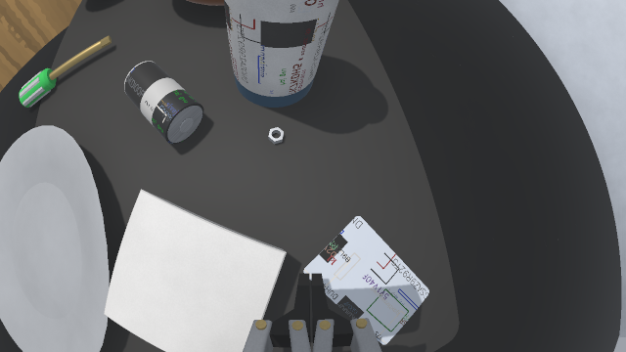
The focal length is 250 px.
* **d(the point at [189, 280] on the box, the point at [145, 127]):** 12.1 cm.
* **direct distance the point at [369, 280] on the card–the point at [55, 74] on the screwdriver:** 34.2 cm.
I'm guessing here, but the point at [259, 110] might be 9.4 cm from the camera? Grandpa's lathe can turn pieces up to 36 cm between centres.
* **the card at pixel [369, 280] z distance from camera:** 15.3 cm.
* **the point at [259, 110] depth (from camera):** 17.1 cm.
